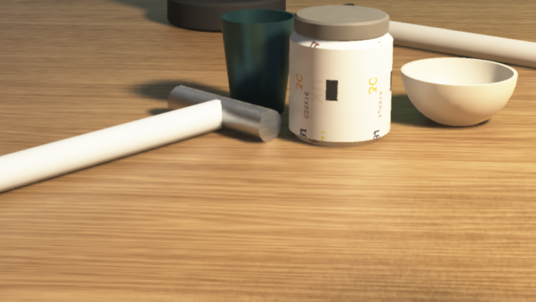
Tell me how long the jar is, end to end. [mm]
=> 116 millimetres.
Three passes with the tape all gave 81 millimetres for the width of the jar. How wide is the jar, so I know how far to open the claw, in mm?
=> 81 millimetres.
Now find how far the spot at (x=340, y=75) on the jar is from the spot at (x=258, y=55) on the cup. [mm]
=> 105 millimetres.
